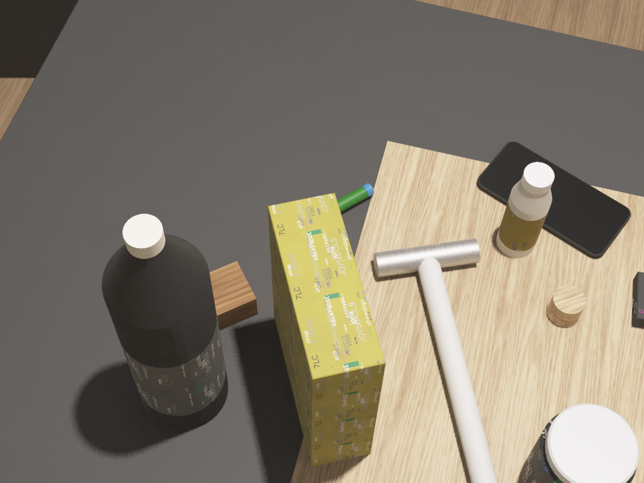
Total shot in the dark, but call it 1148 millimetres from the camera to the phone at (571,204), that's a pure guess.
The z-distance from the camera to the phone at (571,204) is 1143 millimetres.
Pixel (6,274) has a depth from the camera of 1100 millimetres.
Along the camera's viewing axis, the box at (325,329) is 828 millimetres out.
